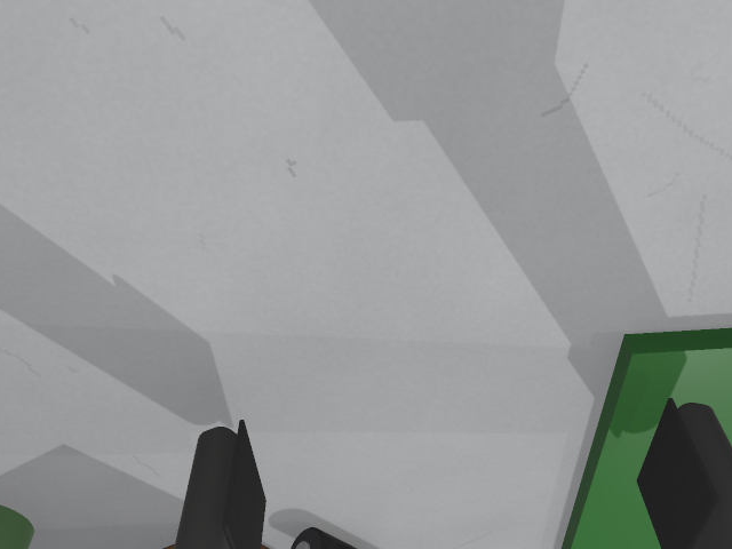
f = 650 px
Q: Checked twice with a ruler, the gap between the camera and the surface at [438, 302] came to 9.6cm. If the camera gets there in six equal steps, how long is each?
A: It works out to 1.6cm.
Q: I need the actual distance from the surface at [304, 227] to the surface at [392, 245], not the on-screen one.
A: Straight line: 1.2cm.
